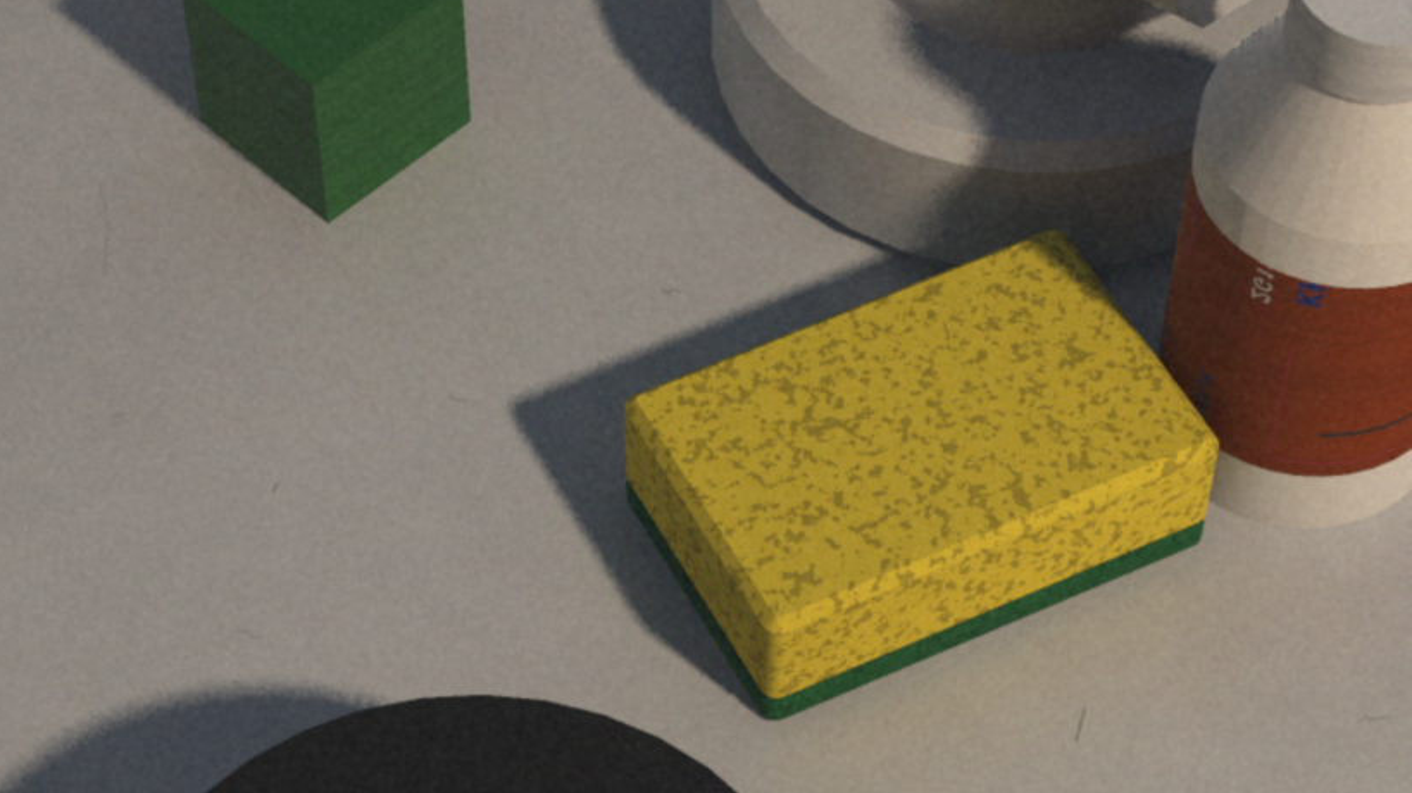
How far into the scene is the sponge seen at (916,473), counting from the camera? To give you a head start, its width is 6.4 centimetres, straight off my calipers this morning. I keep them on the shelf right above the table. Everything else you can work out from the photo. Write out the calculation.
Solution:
Actual size ≈ 6.4 cm, as given
Edges: (853, 307), (990, 631)
Size in pixels = sqrt((990 - 853)^2 + (631 - 307)^2) = 352 px
Focal length ≈ 3780 px
Distance = focal length * actual size / size in pixels = 3780 * 6.4 / 352 = 68.7 cm
